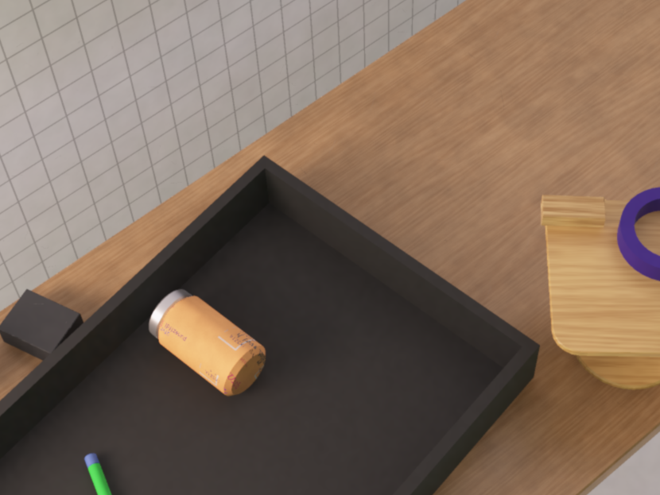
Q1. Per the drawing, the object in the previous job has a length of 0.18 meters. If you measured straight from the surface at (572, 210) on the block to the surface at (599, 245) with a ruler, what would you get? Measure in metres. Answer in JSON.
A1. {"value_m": 0.05}

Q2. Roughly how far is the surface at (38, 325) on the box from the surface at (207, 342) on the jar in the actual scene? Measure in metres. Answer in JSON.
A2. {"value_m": 0.21}

